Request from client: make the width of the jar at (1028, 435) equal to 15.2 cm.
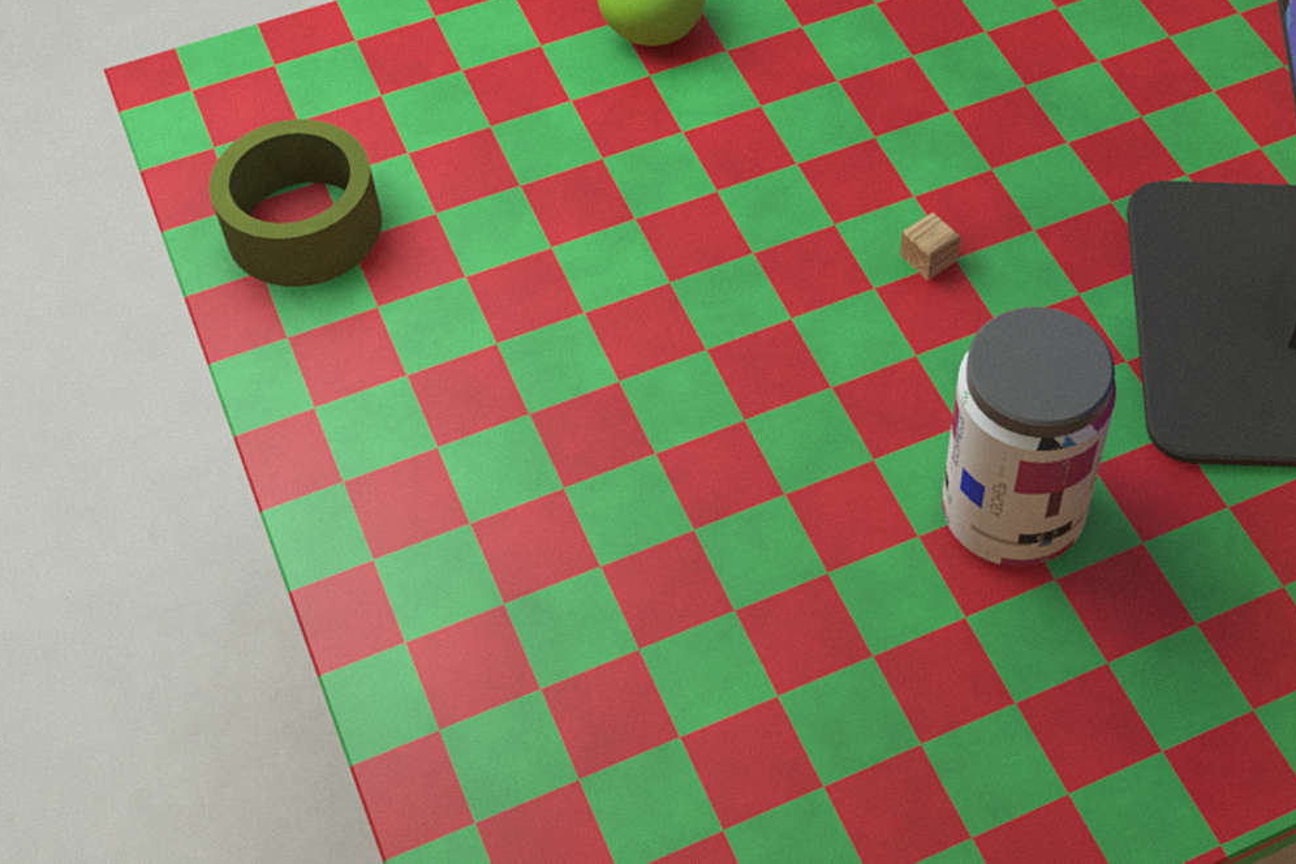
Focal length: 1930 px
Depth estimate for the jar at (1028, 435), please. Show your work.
Actual size ≈ 8.1 cm
Edge pixels: (953, 417), (1101, 454)
Size in pixels = sqrt((1101 - 953)^2 + (454 - 417)^2) = 153 px
Depth = focal length * actual size / size in pixels = 1930 * 8.1 / 153 = 102.2 cm
